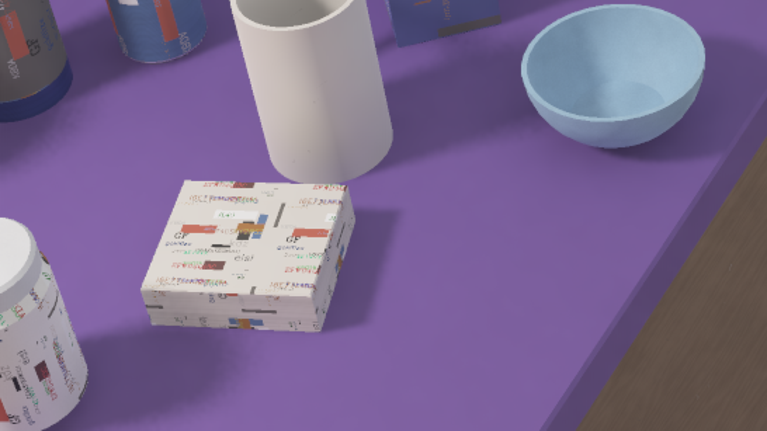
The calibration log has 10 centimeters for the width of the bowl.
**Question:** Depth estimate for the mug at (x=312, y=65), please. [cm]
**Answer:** 112.7 centimeters.

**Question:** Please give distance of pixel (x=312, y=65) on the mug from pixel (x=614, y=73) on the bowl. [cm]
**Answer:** 18.7 centimeters.

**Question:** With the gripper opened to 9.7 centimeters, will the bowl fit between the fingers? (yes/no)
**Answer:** No.

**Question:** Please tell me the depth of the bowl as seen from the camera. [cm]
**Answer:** 120.9 centimeters.

